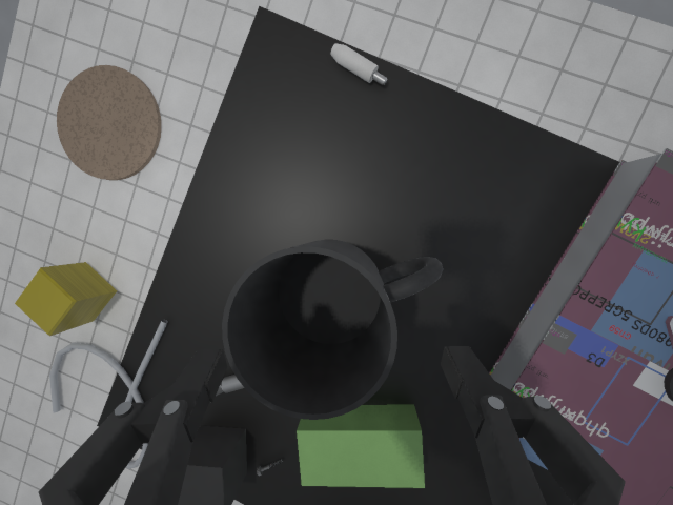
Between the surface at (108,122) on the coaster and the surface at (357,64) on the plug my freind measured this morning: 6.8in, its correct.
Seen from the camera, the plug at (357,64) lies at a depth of 6.5in.
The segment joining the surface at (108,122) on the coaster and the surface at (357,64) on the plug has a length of 6.8in.
